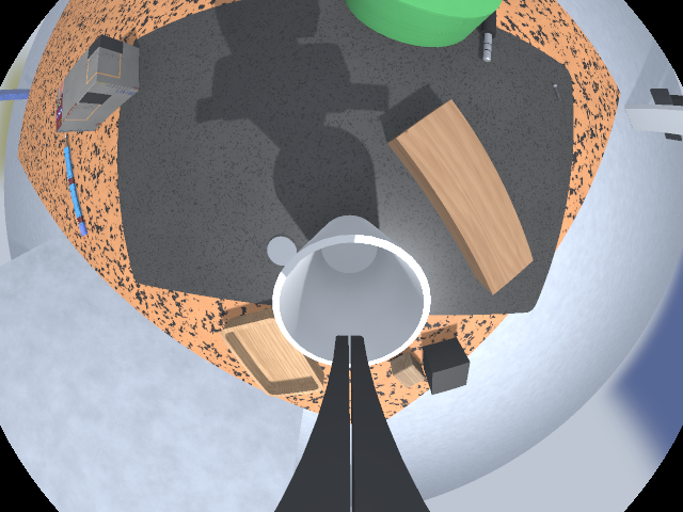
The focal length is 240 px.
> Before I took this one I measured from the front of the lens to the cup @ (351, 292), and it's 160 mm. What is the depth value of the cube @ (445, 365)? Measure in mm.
185 mm.
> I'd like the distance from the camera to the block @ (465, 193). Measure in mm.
132 mm.
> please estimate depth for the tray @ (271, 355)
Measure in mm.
220 mm from the camera.
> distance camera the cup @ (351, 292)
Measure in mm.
Depth: 160 mm.
